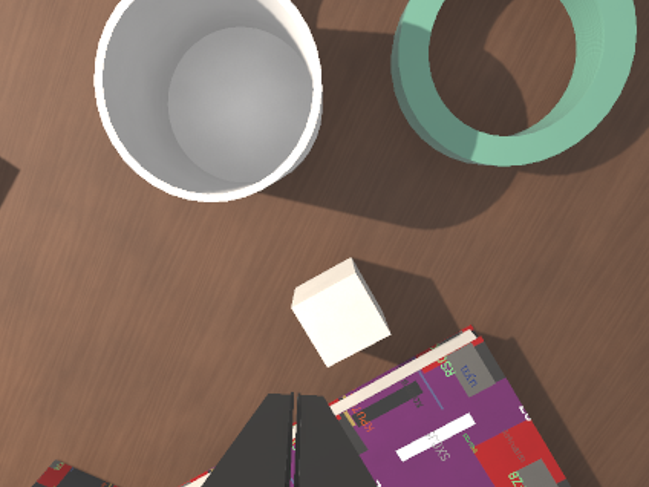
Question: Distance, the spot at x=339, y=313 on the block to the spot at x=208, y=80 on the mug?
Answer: Somewhere around 5.2 inches.

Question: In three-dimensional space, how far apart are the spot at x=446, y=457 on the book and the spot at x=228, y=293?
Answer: Straight line: 5.8 inches.

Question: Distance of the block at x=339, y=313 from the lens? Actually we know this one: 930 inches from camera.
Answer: 930 inches can't be right. It looks like about 9.1 inches.

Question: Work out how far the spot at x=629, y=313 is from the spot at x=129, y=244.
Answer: Just about 10.8 inches.

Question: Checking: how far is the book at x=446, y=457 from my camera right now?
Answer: Somewhere near 10.4 inches.

